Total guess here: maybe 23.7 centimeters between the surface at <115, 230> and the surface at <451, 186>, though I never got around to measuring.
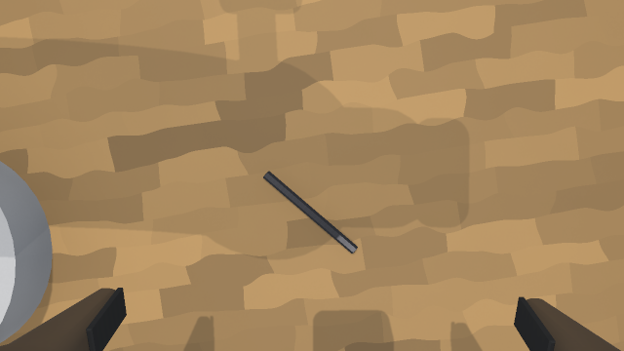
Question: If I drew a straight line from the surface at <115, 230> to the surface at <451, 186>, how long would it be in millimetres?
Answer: Somewhere around 146 mm.

